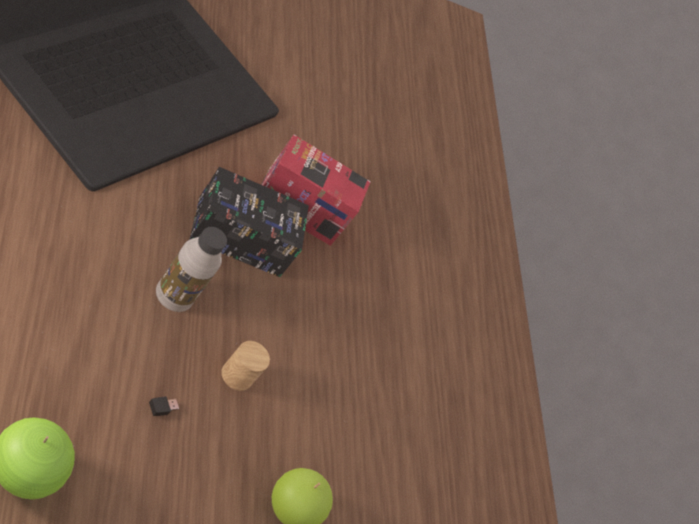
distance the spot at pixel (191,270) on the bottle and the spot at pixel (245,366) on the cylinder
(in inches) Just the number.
4.9
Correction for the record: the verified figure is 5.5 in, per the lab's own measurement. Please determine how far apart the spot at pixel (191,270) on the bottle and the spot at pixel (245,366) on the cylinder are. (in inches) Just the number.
5.5
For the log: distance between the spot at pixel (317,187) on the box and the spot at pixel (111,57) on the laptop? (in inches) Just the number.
14.7
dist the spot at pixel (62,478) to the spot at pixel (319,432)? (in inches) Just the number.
15.6
